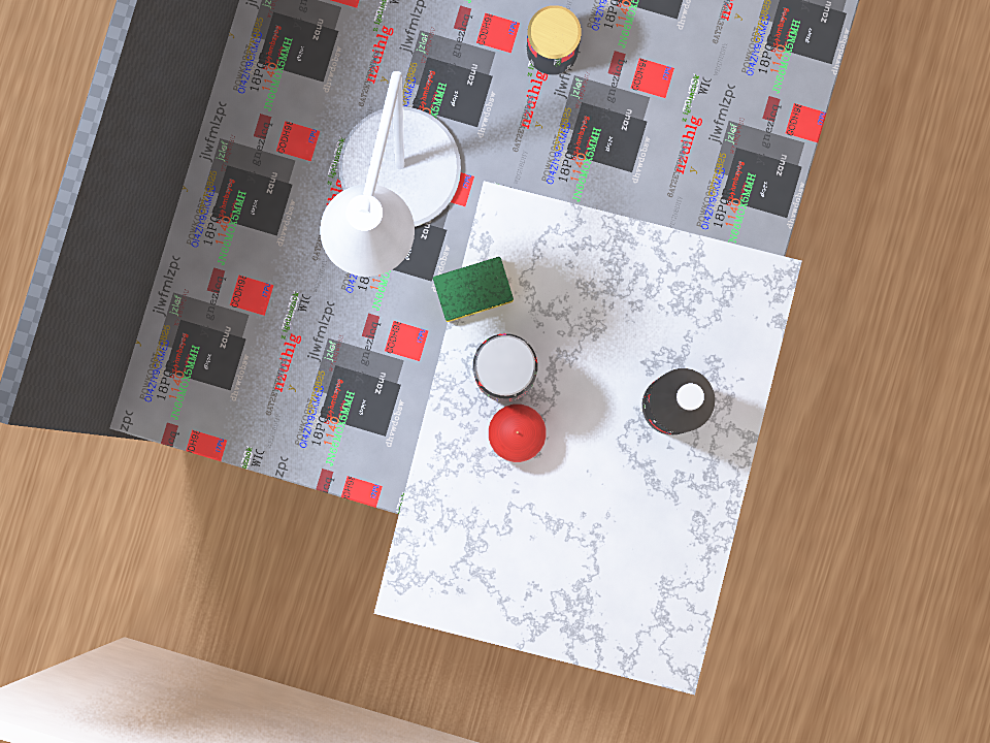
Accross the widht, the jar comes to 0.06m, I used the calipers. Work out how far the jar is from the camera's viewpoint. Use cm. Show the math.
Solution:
Physical size ~ 6.0 cm (as stated)
Opposite edges: (473, 374), (536, 361)
Apparent size = sqrt((536 - 473)**2 + (374 - 361)**2) = 64 px
Focal length ~ 2330 px
Distance = focal length * physical size / apparent size = 2330 * 6.0 / 64 = 218.4 cm
